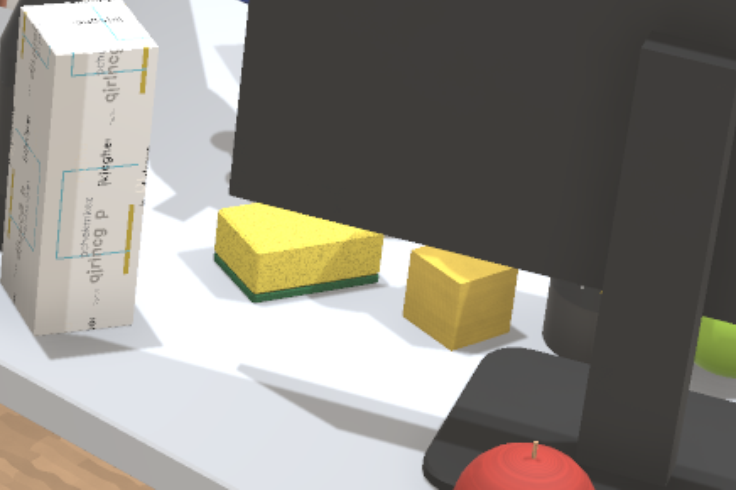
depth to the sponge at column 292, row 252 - 2.22 m
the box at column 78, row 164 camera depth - 2.12 m
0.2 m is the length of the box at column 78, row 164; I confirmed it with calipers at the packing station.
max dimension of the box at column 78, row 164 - 0.2 m
